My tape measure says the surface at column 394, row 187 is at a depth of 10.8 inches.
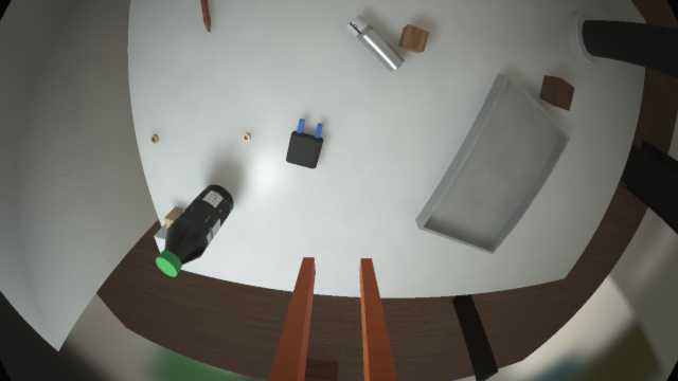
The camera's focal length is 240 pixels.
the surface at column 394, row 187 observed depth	10.8 inches
